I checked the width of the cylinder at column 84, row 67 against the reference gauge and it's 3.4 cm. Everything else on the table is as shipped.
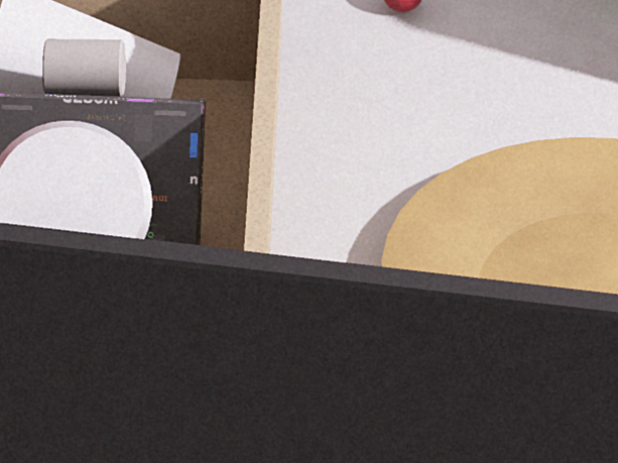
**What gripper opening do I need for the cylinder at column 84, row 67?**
3.4 cm

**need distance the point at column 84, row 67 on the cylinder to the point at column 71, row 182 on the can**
roughly 13.7 cm

